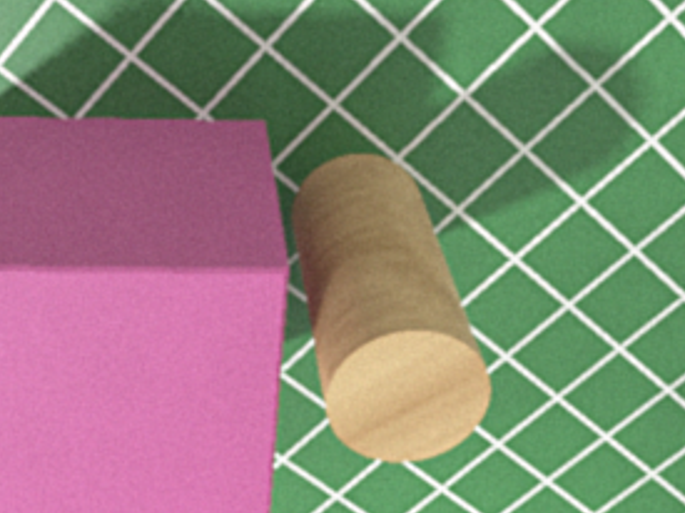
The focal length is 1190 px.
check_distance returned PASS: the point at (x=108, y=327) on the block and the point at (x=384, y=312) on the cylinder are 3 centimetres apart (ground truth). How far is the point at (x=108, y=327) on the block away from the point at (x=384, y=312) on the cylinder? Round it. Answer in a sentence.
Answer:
The answer is 3 centimetres.
